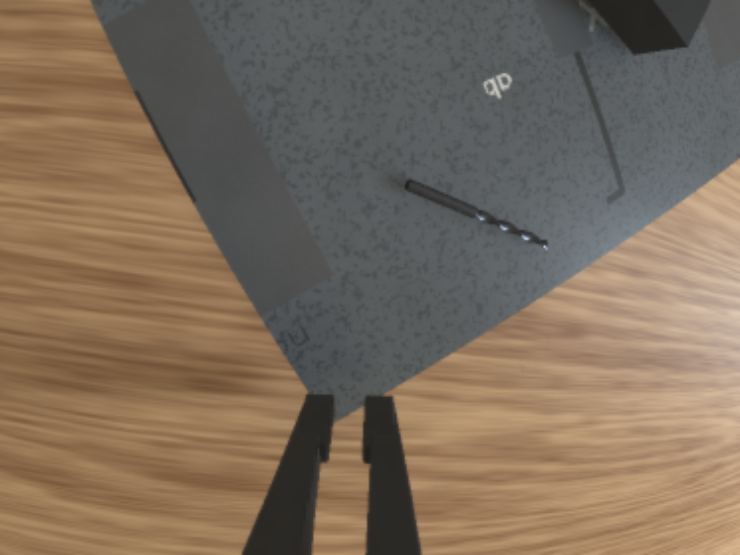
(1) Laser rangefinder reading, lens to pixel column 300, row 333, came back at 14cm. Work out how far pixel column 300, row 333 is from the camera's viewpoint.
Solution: 14cm
